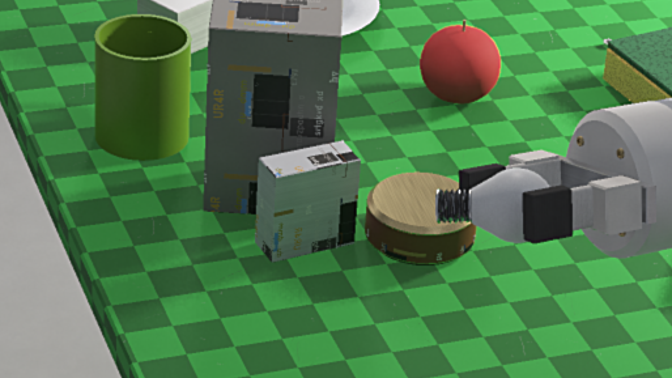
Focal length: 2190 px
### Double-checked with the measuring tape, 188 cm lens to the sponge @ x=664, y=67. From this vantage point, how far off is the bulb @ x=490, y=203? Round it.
The depth is 103 cm.

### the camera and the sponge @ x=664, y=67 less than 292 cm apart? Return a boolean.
true

